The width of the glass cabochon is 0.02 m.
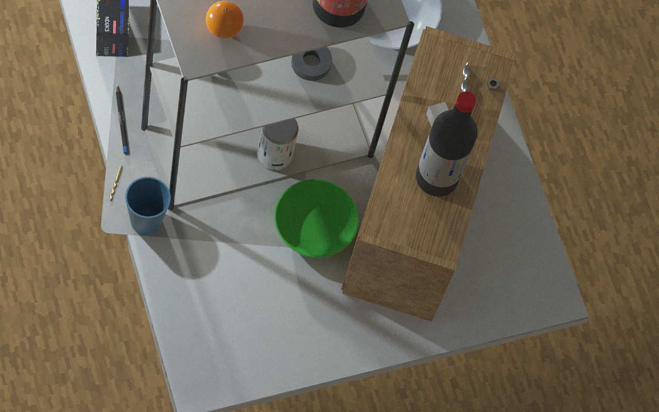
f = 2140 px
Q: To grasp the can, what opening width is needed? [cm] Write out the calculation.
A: Depth ≈ 386.1 cm
Opposite edges: (259, 139), (294, 146)
Size in the image = √((294 - 259)² + (146 - 139)²) = 36 px
Physical size = depth × size in the image / focal length = 386.1 × 36 / 2140 = 6.5 cm
